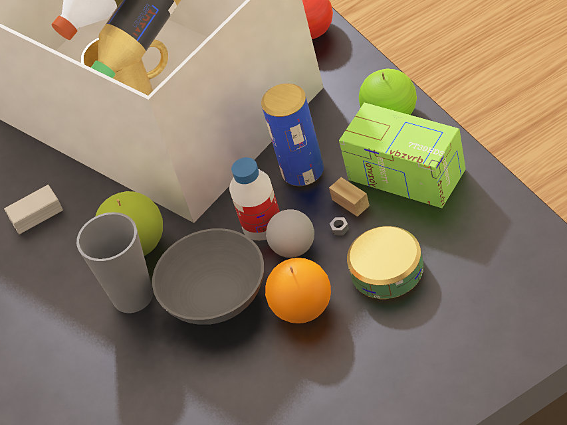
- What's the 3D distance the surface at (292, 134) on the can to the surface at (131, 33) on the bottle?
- Around 0.8 feet.
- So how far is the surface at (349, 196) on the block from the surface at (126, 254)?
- Roughly 0.9 feet.
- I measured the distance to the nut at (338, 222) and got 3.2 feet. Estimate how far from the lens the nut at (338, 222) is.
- No need to estimate: it's 3.2 feet.
